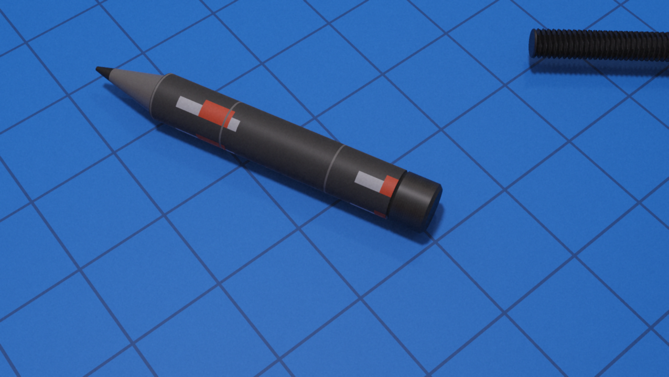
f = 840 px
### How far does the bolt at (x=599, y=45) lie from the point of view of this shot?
0.271 m.

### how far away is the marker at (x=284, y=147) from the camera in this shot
0.247 m.

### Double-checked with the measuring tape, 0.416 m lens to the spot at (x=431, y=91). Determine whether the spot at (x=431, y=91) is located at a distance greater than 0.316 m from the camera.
Yes.

